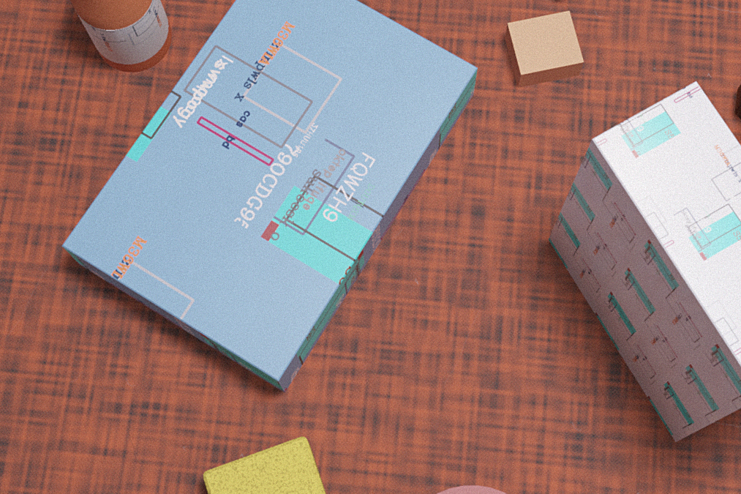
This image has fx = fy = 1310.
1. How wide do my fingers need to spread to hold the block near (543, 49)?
about 47 mm
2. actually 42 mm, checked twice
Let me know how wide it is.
42 mm
